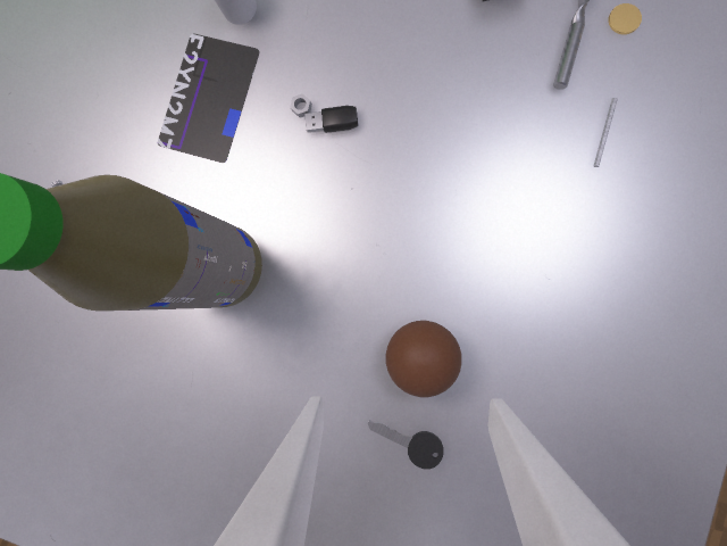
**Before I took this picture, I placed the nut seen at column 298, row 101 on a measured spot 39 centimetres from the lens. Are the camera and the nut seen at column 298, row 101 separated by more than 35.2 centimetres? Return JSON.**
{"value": true}

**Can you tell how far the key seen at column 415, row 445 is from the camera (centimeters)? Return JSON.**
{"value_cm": 36.2}

